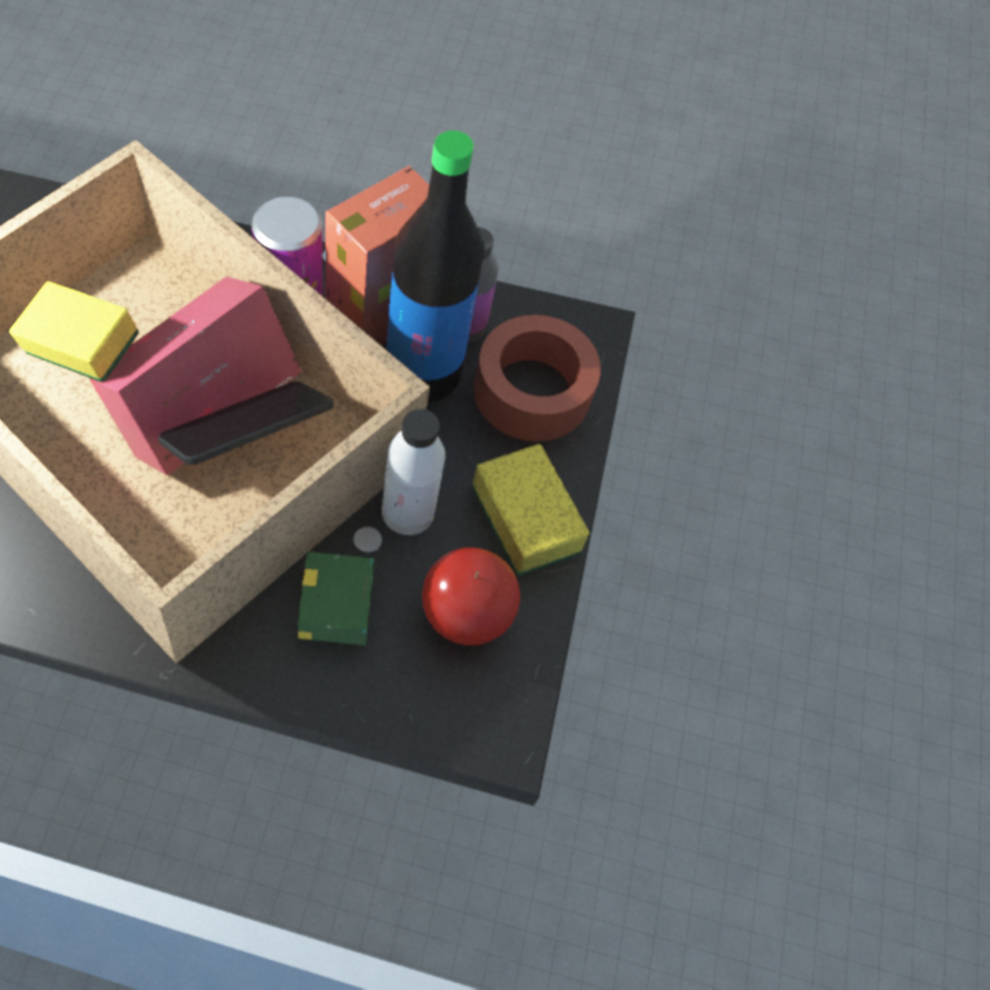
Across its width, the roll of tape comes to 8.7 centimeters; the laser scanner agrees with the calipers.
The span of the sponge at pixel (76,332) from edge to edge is 5.3 centimeters.
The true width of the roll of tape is 8.7 centimeters.
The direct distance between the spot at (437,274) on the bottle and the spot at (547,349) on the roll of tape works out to 17.1 centimeters.
